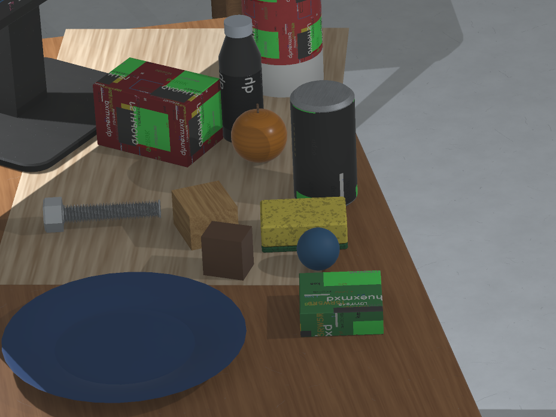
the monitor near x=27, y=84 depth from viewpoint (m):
3.13
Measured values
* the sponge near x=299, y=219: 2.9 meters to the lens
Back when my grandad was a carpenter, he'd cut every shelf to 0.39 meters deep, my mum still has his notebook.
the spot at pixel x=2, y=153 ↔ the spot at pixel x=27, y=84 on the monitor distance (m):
0.11
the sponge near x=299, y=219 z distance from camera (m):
2.9
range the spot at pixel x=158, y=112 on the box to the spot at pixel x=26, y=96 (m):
0.19
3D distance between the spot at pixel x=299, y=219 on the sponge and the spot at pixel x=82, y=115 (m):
0.37
